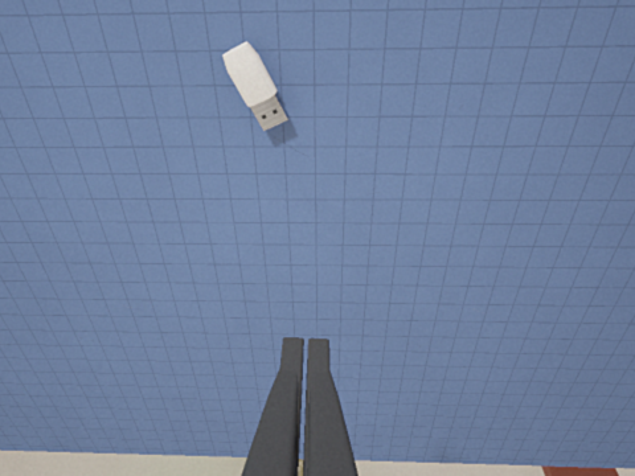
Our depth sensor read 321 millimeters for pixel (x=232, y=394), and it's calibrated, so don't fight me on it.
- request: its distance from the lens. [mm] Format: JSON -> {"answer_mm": 321}
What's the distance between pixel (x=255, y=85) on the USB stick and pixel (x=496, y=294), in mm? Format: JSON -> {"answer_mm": 173}
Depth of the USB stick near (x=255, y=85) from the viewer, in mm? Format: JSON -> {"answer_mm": 184}
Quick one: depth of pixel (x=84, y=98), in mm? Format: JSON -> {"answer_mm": 196}
